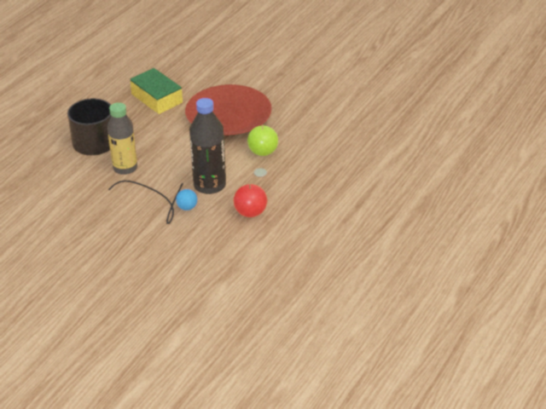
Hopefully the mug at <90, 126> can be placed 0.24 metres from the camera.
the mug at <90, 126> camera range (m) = 2.17
